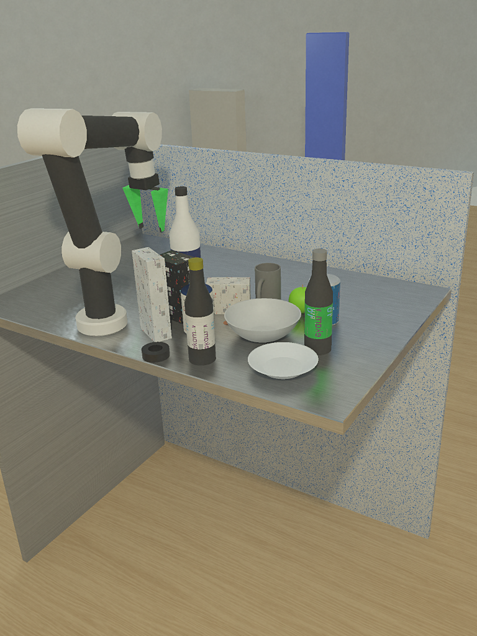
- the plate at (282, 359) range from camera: 1.39m
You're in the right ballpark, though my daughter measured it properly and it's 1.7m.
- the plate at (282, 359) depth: 1.7m
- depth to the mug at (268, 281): 1.94m
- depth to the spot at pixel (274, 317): 1.9m
